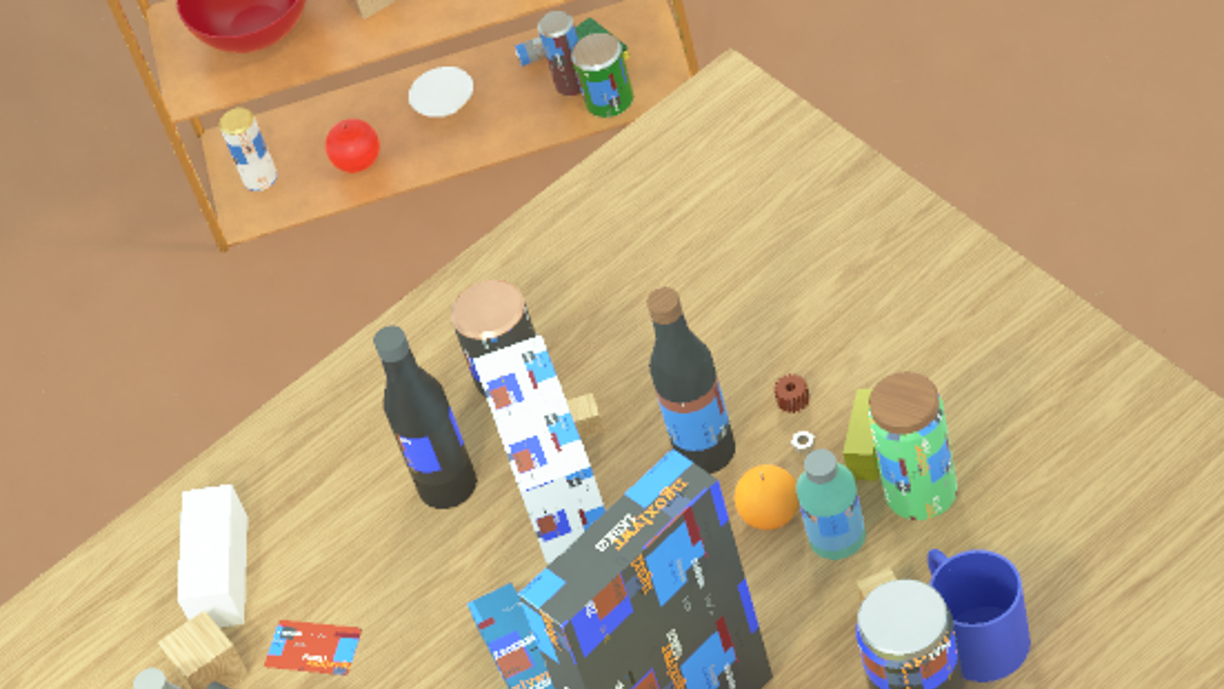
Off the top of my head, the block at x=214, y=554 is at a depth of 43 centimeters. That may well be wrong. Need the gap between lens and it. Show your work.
Actual size: about 6.3 cm
Edge pixels: (181, 555), (245, 555)
Apparent size = 245 - 181 = 64 px
Focal length: about 3110 px
Depth = focal length * actual size / apparent size = 3110 * 6.3 / 64 = 306.1 cm
